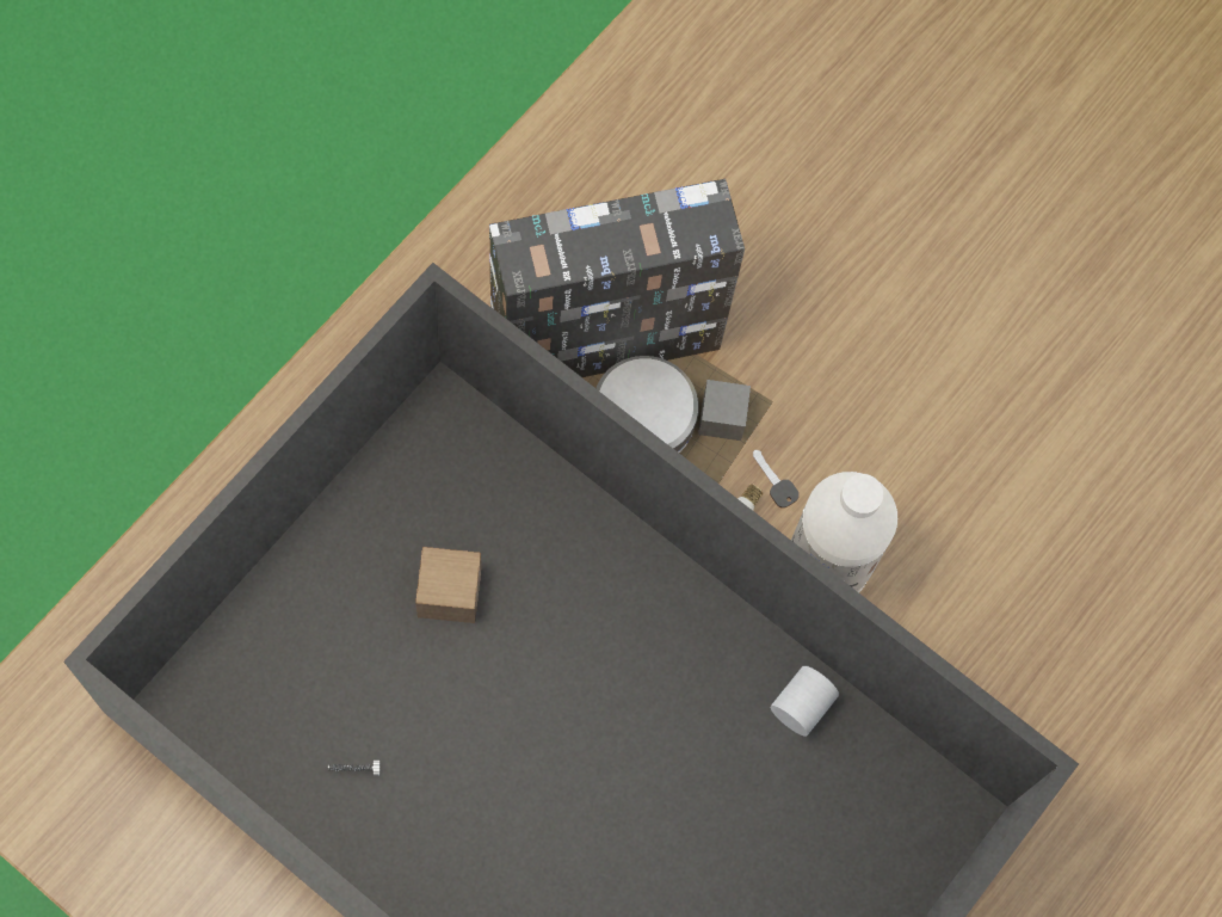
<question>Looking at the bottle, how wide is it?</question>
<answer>0.2 ft.</answer>
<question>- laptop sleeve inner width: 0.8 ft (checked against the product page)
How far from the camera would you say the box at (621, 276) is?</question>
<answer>5.4 ft.</answer>
